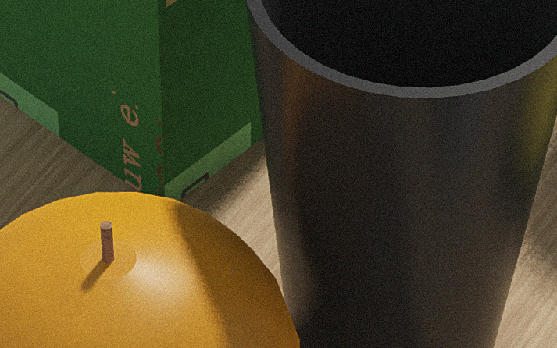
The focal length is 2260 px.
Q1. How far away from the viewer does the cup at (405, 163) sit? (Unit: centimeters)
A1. 46.5

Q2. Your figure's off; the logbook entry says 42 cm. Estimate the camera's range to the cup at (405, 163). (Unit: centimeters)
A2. 42

